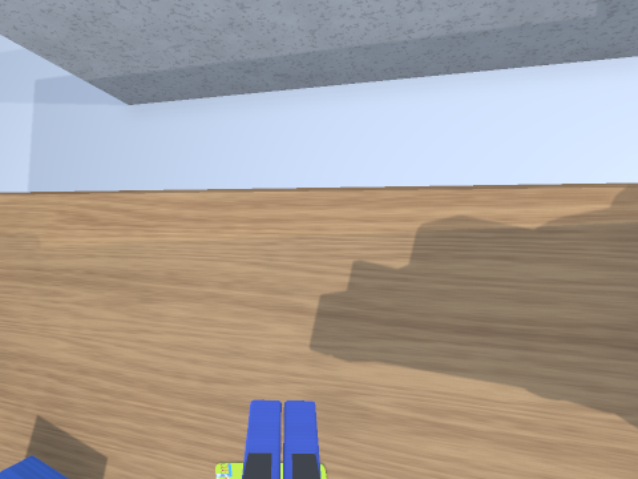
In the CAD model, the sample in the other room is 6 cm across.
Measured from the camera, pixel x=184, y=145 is 93 cm away.
